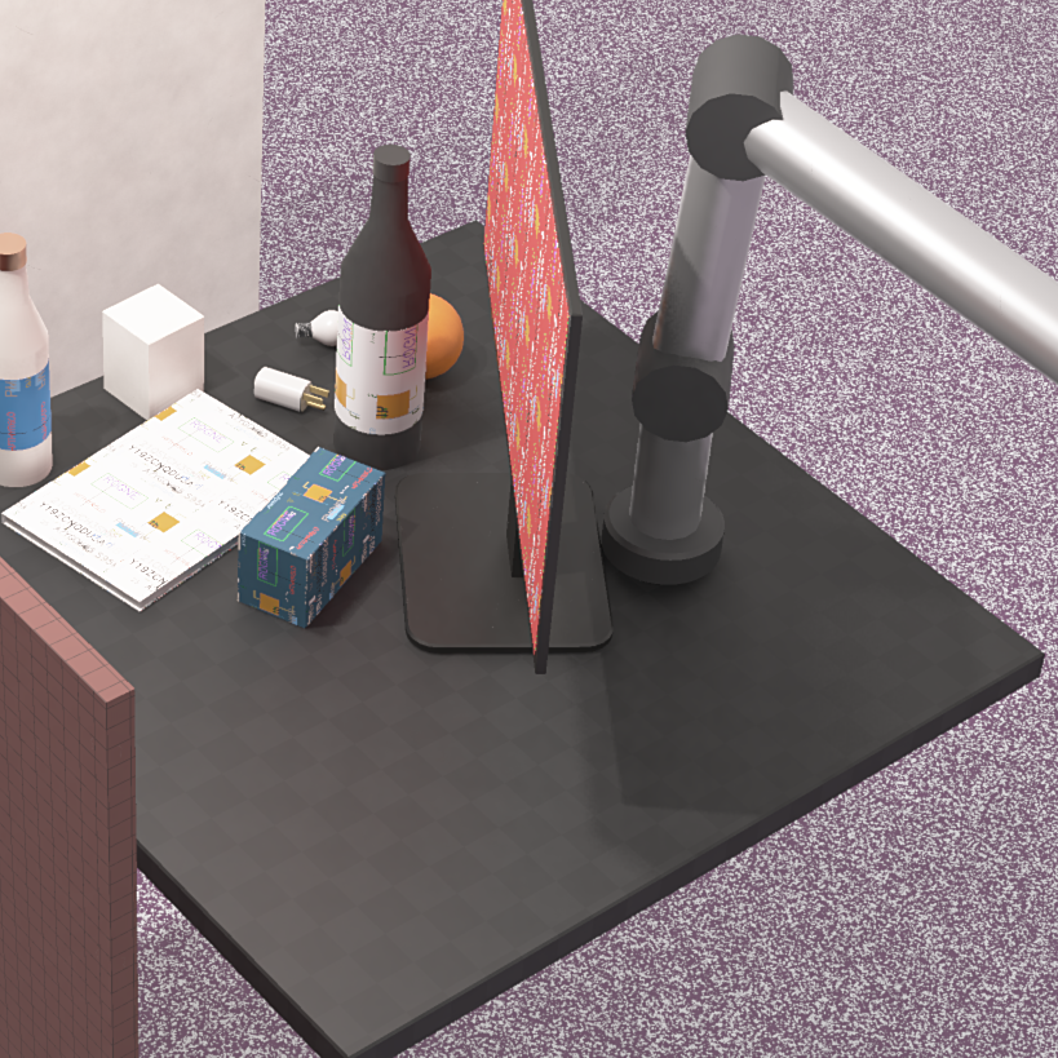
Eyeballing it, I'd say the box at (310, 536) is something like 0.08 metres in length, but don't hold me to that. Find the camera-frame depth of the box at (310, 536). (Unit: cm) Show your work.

Real size ≈ 15.0 cm
Opposite edges: (250, 605), (369, 468)
Apparent size = √((369 - 250)² + (605 - 468)²) = 181 px
Focal length ≈ 3180 px
Depth = focal length · real size / apparent size = 3180 · 15.0 / 181 = 263.5 cm
